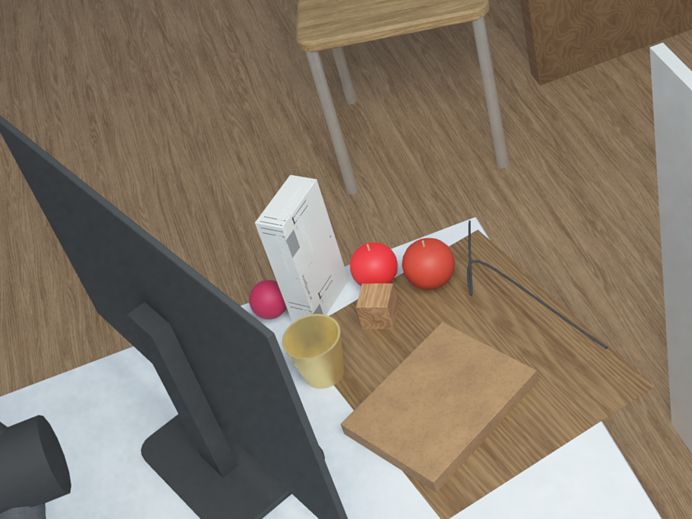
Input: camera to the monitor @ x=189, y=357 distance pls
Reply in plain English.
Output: About 1.34 m from the camera.
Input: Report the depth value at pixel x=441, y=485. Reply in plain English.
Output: Depth: 1.41 m.
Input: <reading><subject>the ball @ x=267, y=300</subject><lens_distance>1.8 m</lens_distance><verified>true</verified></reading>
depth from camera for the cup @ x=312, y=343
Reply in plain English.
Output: It's 1.74 m away.
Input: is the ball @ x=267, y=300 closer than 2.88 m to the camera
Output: yep
